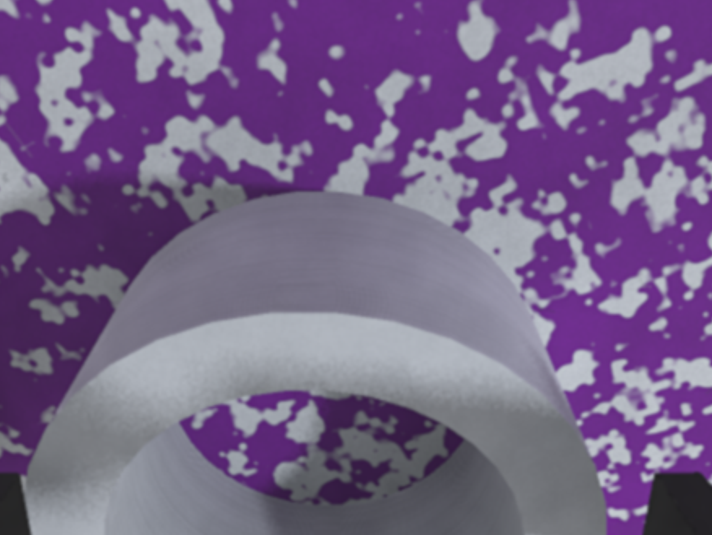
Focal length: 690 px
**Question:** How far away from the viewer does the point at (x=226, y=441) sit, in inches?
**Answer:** Around 6.9 inches.

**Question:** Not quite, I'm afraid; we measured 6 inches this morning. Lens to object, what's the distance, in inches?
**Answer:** No need to estimate: it's 6 inches.

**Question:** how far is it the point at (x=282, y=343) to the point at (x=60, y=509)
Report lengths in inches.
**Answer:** 1.8 inches

